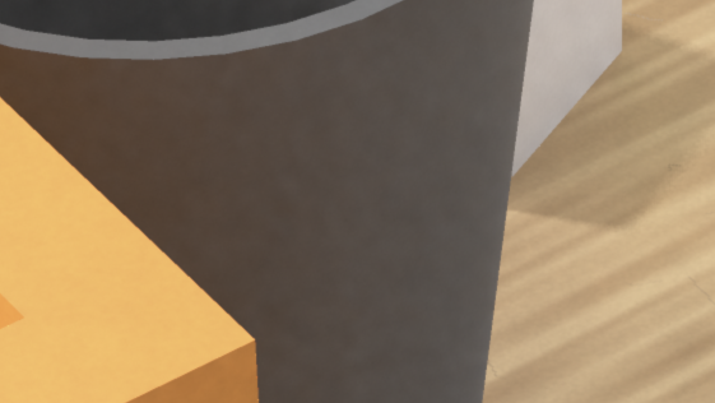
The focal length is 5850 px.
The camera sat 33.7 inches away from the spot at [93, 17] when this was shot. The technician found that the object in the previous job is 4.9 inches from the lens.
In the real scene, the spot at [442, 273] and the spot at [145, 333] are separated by 7.9 inches, point to point.
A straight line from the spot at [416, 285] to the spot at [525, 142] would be 6 inches long.
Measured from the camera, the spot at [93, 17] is 33.7 inches away.
